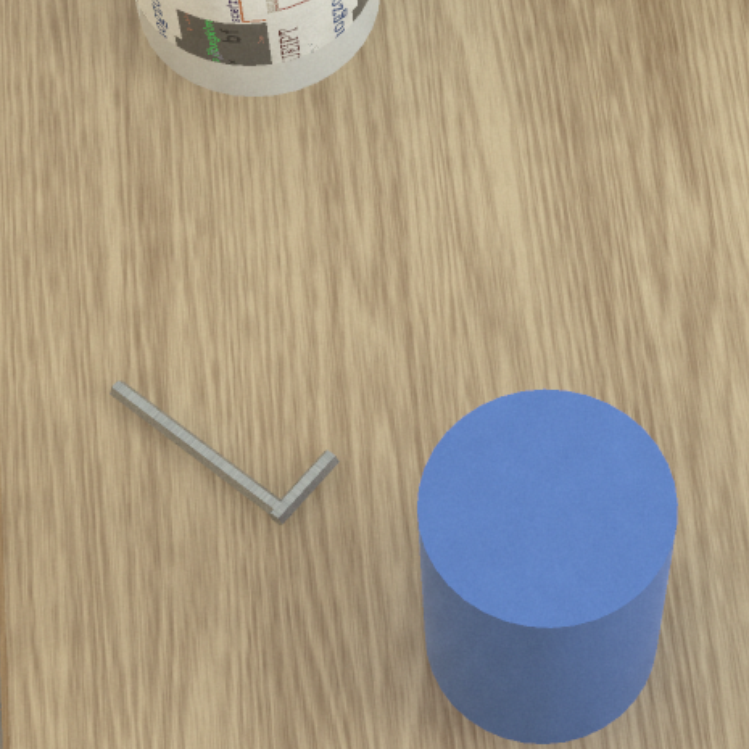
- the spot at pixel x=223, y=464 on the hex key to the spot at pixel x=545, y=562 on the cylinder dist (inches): 4.7
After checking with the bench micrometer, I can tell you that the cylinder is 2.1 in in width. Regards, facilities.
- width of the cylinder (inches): 2.1
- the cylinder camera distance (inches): 21.8
